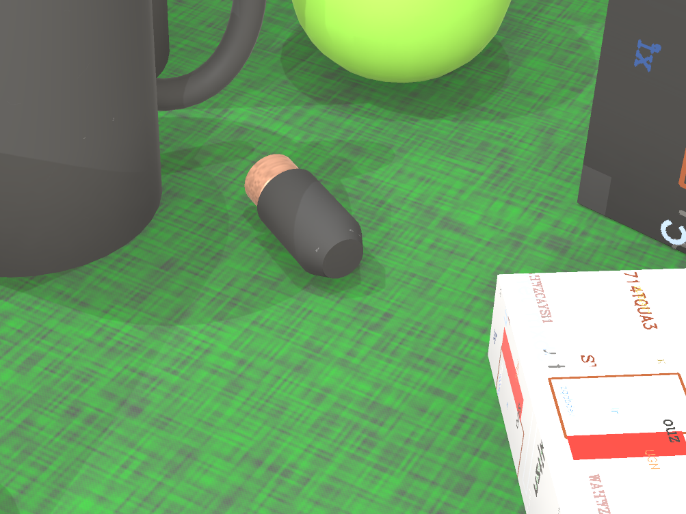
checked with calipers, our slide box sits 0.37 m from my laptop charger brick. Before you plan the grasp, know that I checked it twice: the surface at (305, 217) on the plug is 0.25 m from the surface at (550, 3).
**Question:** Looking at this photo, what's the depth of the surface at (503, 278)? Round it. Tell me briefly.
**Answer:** The depth is 0.52 m.

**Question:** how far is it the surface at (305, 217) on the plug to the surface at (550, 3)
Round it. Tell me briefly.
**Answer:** Using the given value, 0.25 m.

